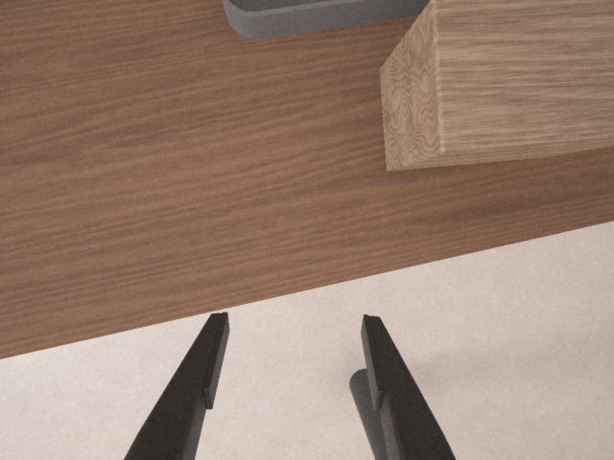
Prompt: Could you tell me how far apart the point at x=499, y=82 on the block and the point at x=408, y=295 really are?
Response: 96.6 cm

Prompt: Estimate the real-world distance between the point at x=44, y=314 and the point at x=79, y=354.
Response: 96.9 cm

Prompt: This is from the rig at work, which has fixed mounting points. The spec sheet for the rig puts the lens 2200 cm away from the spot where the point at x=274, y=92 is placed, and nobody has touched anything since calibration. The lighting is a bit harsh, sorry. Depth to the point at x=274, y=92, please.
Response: That 2200 cm doesn't fit this picture. I'd estimate 19.9 cm.

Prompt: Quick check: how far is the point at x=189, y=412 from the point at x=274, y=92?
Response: 15.6 cm

